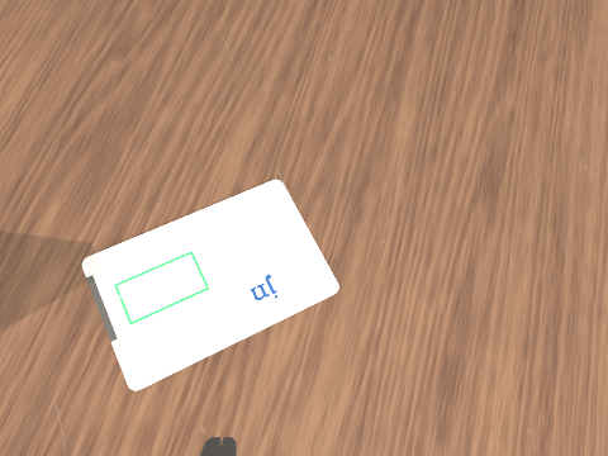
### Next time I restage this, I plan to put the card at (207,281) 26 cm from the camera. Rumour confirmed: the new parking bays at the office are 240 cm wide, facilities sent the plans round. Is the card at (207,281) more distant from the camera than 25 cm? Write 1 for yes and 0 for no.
0

